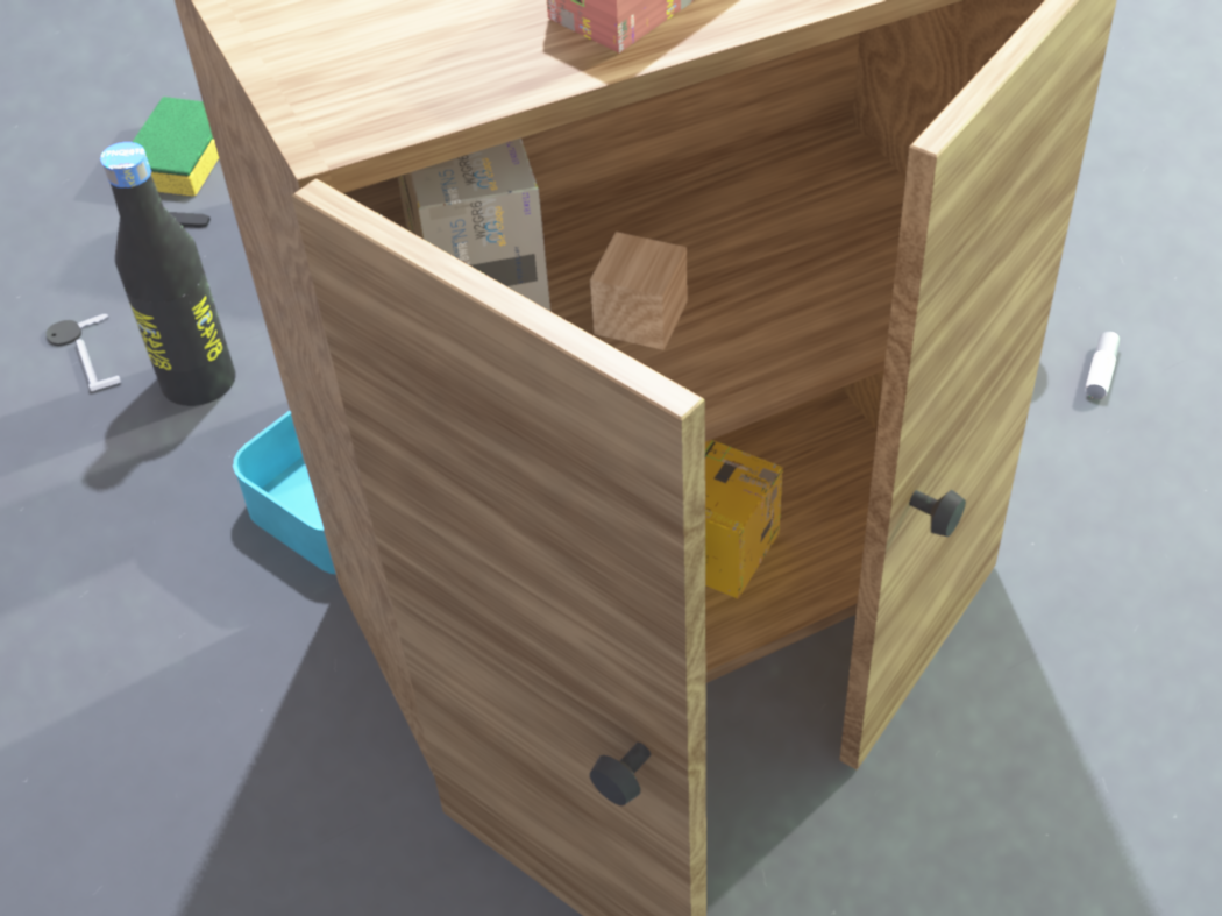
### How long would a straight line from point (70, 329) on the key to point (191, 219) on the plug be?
0.16 metres

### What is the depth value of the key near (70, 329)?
1.38 metres

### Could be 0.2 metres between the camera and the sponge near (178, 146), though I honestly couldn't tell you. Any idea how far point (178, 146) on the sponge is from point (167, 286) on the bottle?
0.32 metres

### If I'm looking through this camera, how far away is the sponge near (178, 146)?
1.5 metres

